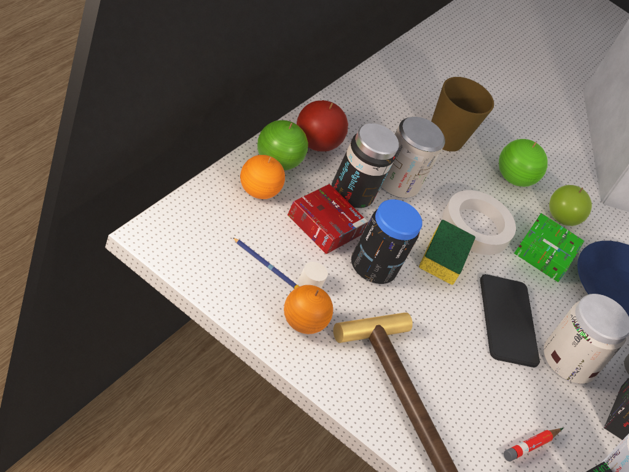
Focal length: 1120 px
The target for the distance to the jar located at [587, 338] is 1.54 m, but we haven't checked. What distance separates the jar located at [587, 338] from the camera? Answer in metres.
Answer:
1.52 m.
